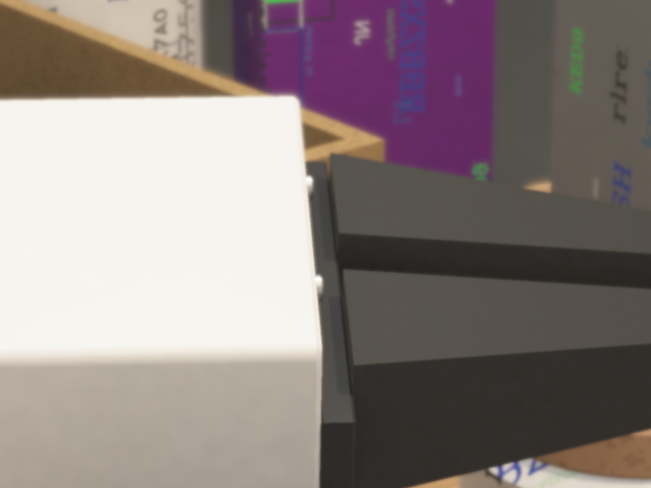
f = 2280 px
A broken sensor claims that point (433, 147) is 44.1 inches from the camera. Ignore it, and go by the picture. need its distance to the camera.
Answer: 36.1 inches.
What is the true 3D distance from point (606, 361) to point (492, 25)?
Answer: 20.1 inches.
